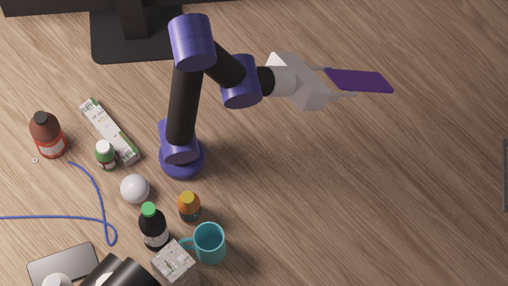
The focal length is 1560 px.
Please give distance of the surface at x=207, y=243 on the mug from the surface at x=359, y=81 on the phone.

about 1.7 ft

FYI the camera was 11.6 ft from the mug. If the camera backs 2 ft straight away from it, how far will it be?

13.6 ft

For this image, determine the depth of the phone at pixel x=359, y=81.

about 11.1 ft

